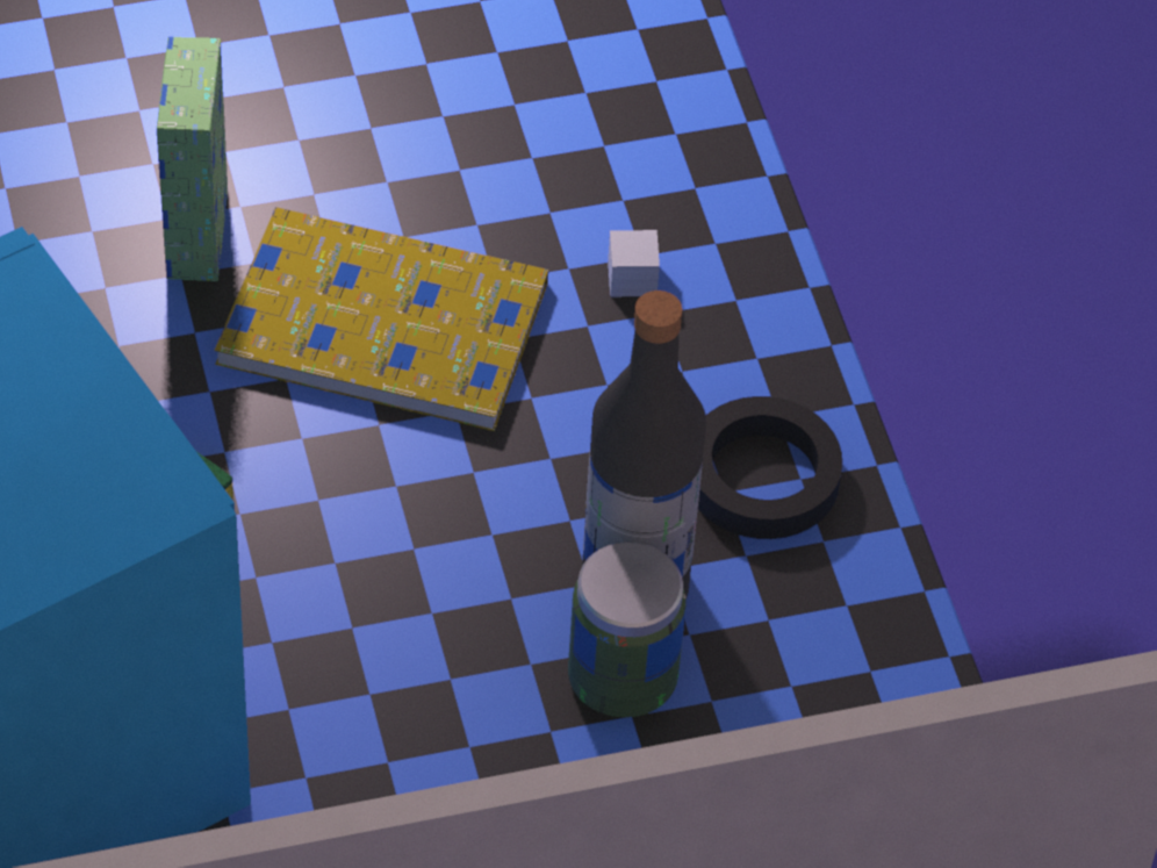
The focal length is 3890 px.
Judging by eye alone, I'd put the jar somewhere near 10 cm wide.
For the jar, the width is 7 cm.
